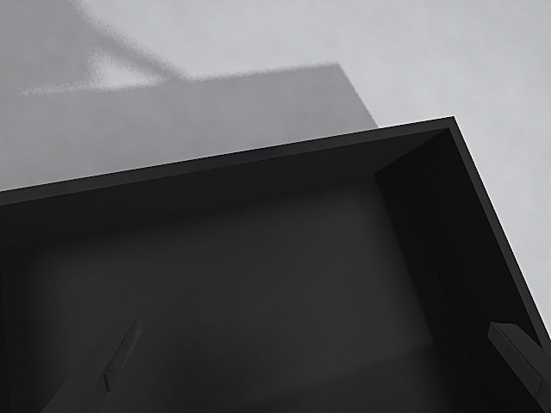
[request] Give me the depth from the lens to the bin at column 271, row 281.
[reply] Approx. 230mm.
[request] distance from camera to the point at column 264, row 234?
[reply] Approx. 238mm.
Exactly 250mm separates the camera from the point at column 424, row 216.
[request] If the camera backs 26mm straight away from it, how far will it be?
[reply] 276mm.
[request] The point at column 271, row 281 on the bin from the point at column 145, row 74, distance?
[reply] Approx. 166mm.
